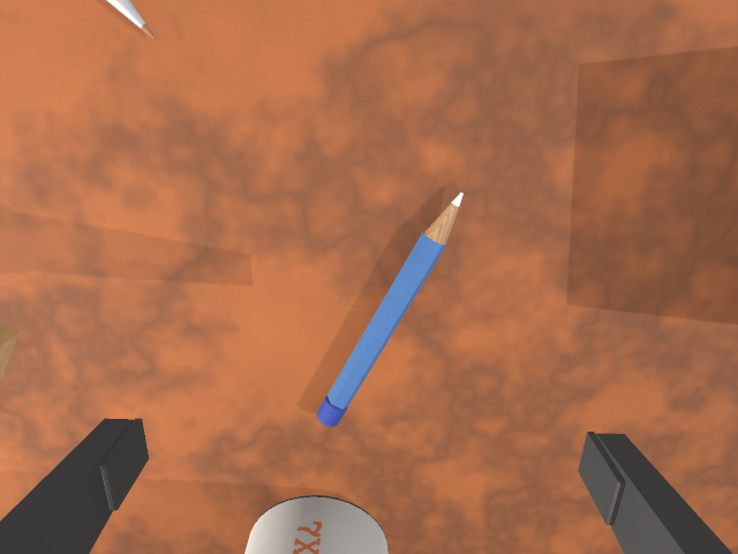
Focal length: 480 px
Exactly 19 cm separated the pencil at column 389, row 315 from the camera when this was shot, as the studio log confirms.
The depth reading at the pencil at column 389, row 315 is 19 cm.
